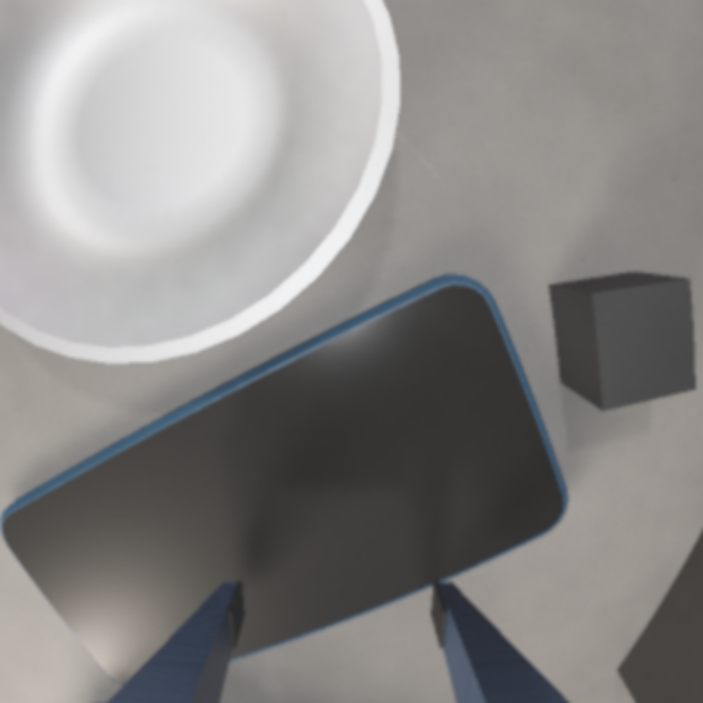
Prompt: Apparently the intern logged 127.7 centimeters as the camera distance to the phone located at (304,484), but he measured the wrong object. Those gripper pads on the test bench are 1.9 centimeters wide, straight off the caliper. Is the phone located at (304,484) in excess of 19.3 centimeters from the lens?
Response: No.

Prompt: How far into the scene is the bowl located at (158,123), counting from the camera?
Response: 11.5 centimeters.

